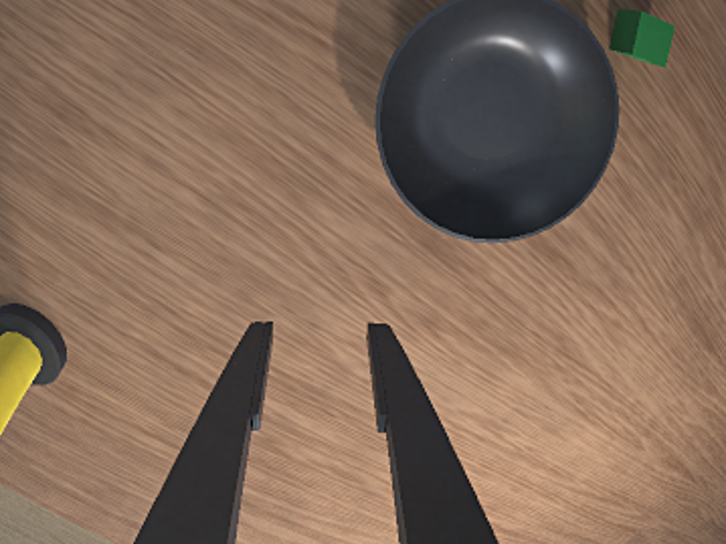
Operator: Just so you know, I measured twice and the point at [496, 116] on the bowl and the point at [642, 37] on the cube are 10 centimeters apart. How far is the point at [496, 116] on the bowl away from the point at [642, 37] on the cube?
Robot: 10 centimeters
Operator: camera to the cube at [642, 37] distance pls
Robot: about 22.7 centimeters
